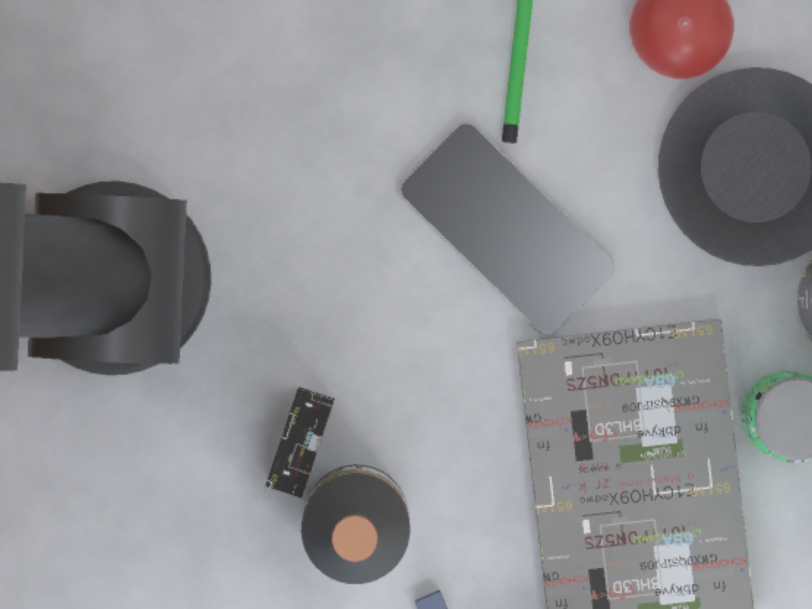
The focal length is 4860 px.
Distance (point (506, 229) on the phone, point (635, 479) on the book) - 0.21 m.
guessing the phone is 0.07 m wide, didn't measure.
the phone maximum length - 0.16 m.
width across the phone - 0.08 m.
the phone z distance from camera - 3.55 m.
